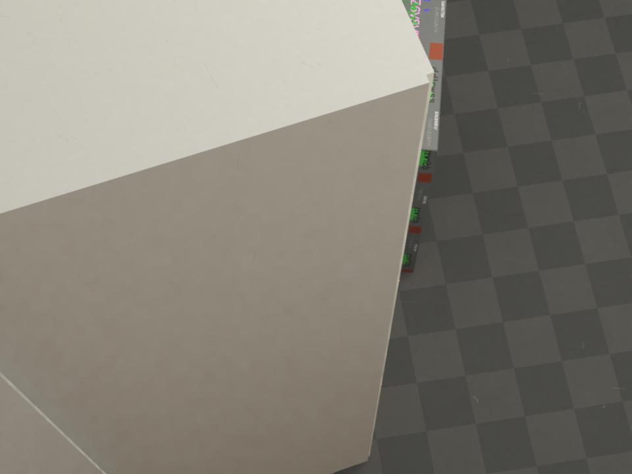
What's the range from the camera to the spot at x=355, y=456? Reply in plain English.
The spot at x=355, y=456 sits about 1.009 metres away.
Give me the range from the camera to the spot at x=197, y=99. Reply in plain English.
About 0.394 metres.
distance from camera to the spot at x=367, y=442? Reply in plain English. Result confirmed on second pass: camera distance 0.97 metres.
You said it's 0.97 metres.
